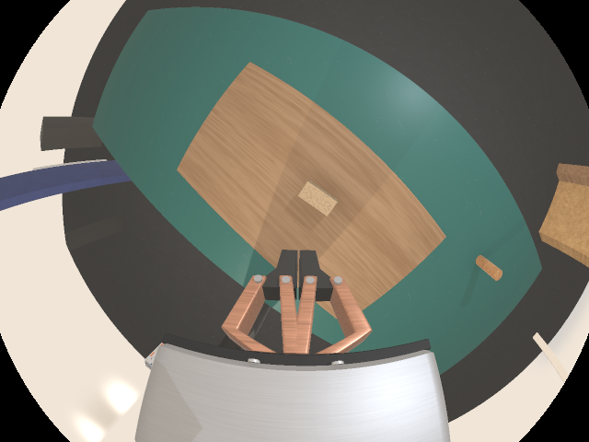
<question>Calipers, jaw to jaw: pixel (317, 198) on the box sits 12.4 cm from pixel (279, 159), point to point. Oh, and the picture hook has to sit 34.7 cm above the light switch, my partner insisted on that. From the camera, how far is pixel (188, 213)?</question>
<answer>49.7 cm.</answer>
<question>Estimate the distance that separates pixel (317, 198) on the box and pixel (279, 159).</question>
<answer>12.4 cm.</answer>
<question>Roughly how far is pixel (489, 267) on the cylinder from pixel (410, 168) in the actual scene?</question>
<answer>31.9 cm.</answer>
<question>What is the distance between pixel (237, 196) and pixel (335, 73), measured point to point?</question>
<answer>36.3 cm.</answer>
